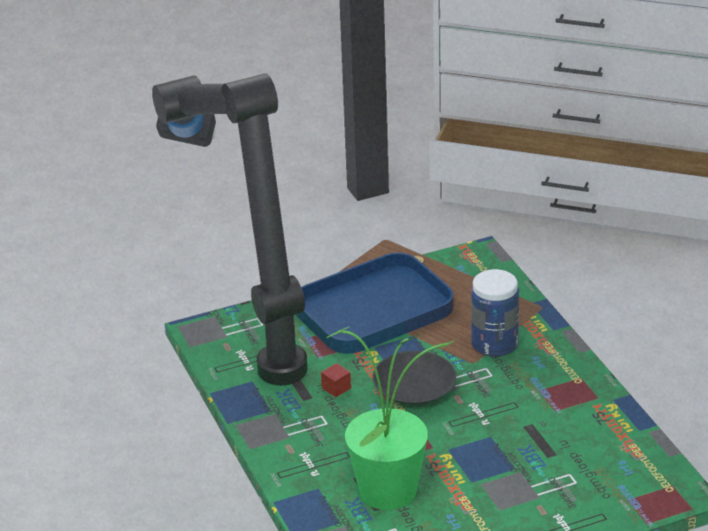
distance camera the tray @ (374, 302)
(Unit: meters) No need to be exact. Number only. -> 3.6
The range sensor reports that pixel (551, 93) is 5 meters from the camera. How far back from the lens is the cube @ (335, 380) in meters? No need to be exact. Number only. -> 3.4
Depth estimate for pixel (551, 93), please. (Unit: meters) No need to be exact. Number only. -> 5
